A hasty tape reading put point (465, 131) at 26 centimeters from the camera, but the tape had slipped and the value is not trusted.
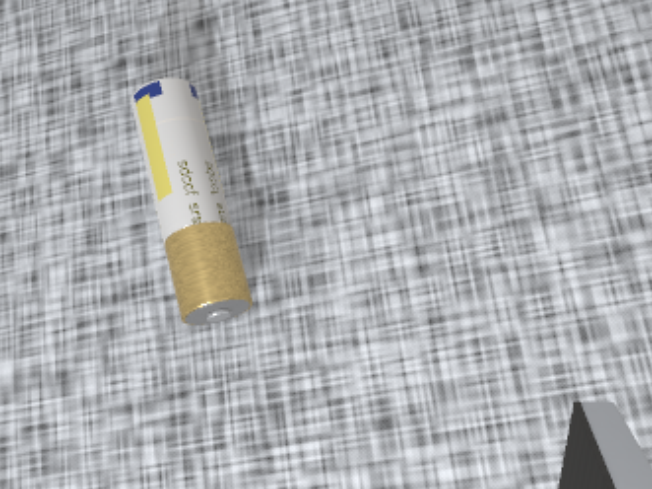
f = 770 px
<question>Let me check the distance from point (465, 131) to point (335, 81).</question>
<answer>3.9 centimeters</answer>
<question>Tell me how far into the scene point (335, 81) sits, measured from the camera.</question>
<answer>21.5 centimeters</answer>
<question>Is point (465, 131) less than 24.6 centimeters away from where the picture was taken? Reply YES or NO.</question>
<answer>YES</answer>
